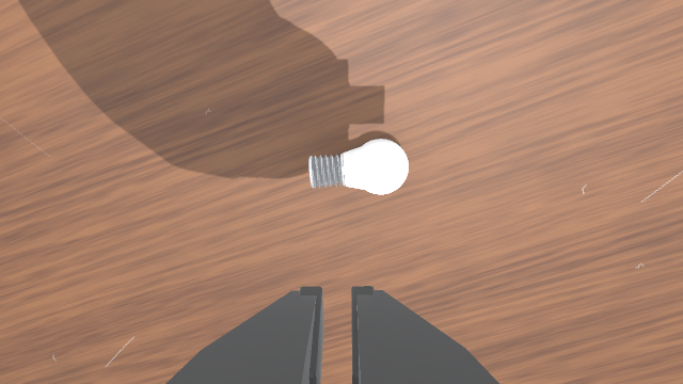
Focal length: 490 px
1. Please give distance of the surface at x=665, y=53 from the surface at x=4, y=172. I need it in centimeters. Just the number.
34
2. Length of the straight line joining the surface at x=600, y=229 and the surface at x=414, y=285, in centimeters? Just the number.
10.9
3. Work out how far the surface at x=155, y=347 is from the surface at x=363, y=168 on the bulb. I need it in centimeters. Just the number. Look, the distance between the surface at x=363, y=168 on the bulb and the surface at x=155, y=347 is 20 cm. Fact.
20
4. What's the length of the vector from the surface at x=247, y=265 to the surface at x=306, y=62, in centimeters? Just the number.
12.9
